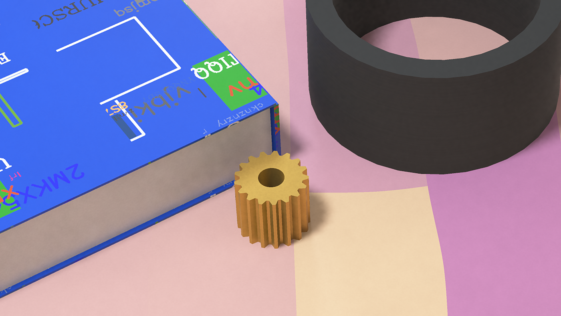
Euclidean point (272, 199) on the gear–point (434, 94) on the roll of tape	67 mm
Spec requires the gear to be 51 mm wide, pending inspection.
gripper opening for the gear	26 mm
